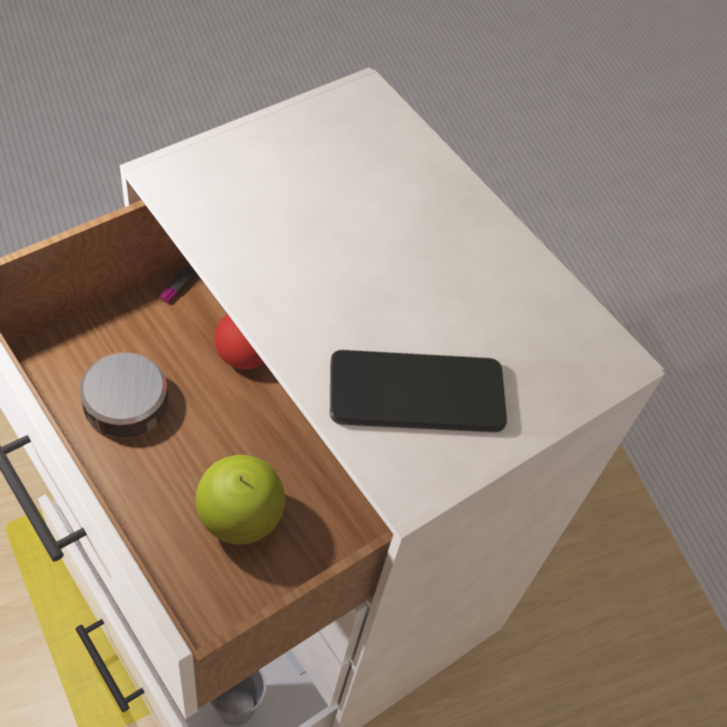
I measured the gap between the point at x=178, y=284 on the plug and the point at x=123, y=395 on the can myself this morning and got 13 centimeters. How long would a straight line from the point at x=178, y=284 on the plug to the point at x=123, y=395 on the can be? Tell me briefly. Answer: Straight line: 13 centimeters.
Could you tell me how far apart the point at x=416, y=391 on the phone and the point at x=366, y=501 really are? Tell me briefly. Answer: I get 14 centimeters.
